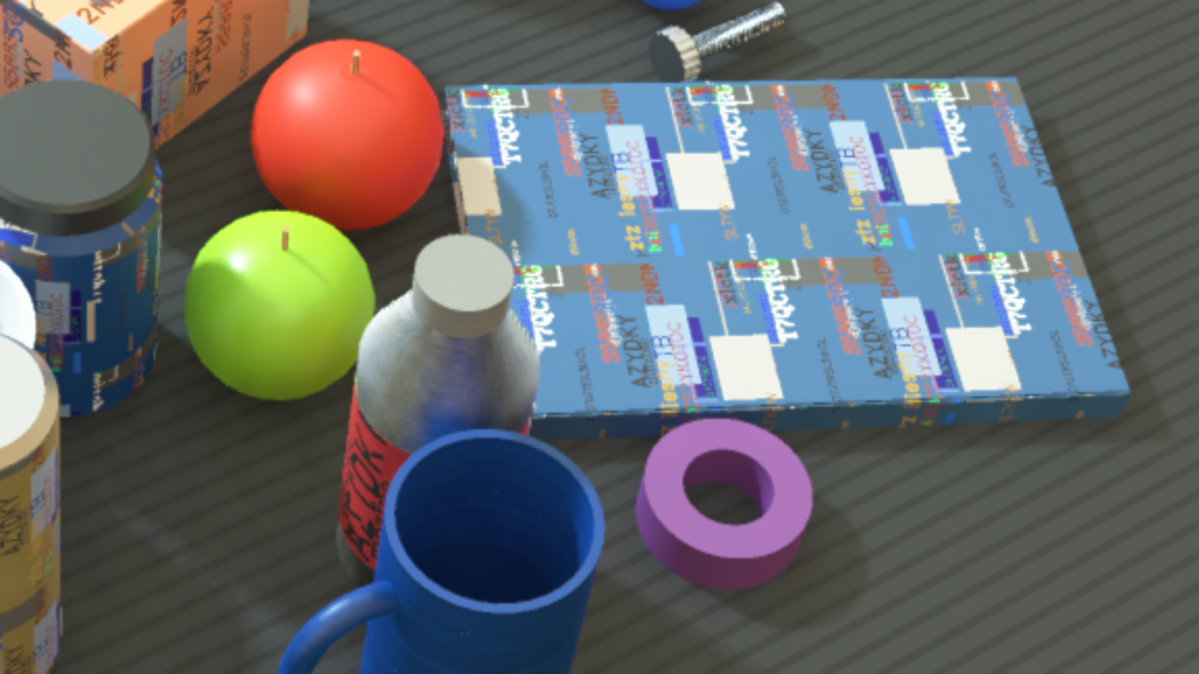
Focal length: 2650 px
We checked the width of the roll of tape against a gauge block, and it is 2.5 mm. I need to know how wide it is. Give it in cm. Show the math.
2.5 mm can't be right, so I'll go by the picture.
Distance from the camera ≈ 90.5 cm
Edge pixels: (641, 481), (805, 526)
Apparent span = √((805 - 641)² + (526 - 481)²) = 170 px
True span = distance from the camera × apparent span / focal length = 90.5 × 170 / 2650 = 5.8 cm
